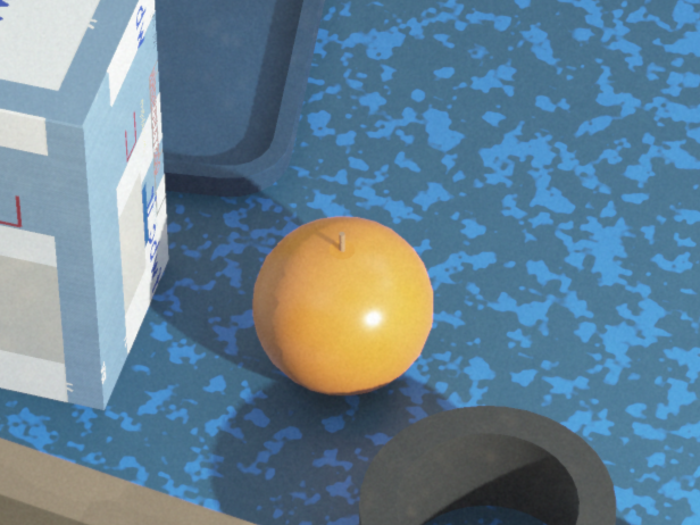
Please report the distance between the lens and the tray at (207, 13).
2.24 m.
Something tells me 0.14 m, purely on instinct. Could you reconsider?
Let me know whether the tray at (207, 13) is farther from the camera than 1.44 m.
Yes.
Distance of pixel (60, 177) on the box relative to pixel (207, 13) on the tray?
0.28 m.
